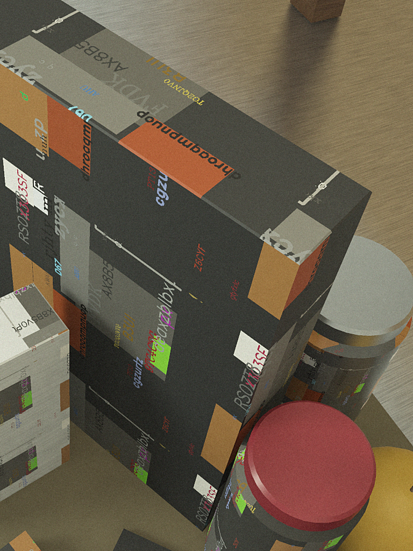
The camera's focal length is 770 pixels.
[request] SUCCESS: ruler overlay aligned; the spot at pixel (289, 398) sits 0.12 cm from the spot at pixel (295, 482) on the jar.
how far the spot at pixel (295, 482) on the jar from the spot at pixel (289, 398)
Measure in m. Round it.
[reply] About 0.12 m, going by the photo. Is 0.12 cm a typo?
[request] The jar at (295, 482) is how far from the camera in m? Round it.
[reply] Looks like 0.37 m.
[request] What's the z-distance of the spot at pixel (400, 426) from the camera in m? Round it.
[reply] That's 1.29 m.
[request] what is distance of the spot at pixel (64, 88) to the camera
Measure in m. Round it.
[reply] 0.33 m.
